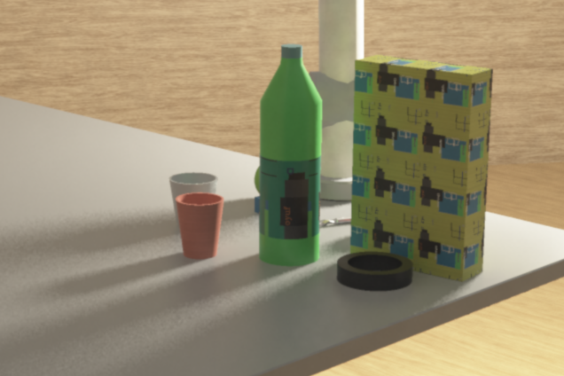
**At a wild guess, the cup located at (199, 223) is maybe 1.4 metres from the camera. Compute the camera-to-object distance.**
2.02 metres

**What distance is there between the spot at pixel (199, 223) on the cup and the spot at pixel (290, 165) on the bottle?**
0.16 metres

